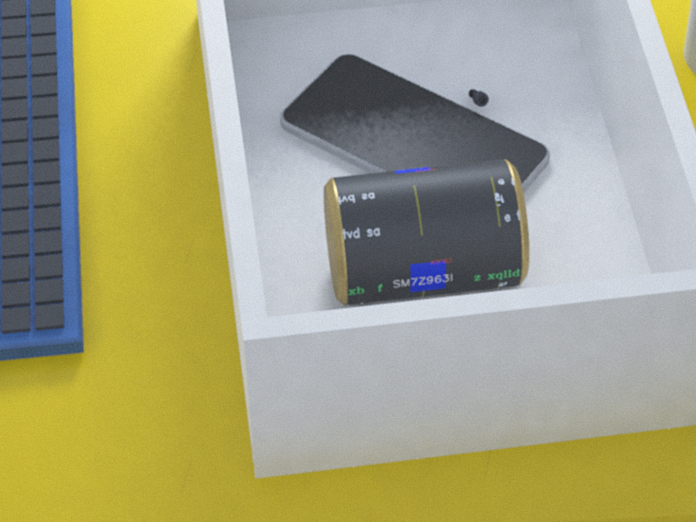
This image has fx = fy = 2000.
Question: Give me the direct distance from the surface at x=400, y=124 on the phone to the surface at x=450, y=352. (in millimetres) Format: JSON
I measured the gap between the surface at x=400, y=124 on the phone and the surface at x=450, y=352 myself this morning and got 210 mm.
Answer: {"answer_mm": 210}

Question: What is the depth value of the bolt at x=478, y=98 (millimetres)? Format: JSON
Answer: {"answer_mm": 1020}

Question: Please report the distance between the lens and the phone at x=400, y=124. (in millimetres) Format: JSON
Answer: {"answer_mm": 1018}

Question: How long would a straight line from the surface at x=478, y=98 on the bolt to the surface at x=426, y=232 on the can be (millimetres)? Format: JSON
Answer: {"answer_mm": 136}

